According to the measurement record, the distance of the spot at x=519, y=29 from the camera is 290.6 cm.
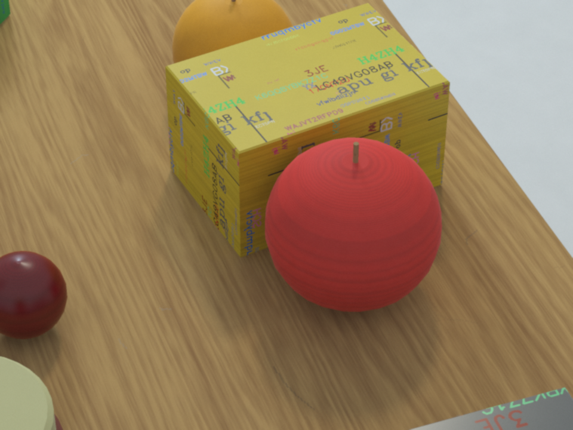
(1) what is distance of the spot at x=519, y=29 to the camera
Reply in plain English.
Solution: That's 290.6 cm.
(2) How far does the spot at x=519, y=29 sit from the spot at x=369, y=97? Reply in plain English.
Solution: Straight line: 194.1 cm.
